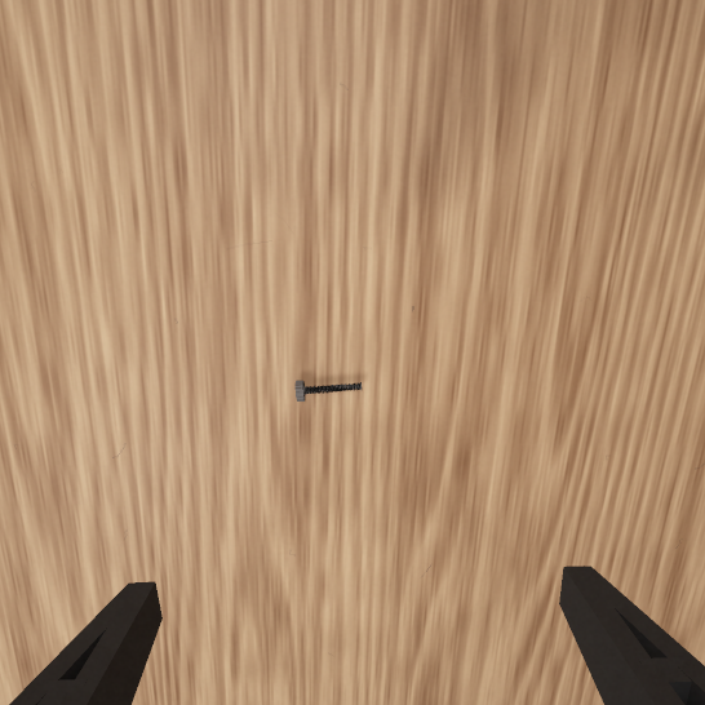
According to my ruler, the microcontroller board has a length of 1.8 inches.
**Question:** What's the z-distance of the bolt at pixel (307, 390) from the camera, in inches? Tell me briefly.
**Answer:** The bolt at pixel (307, 390) is at a depth of 6.8 inches.

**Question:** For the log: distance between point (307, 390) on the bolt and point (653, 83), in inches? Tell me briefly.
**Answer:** A string stretched from point (307, 390) on the bolt to point (653, 83) would measure 5.5 inches.

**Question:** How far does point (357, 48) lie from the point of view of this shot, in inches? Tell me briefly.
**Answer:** Measured from the camera, point (357, 48) is 5.8 inches away.

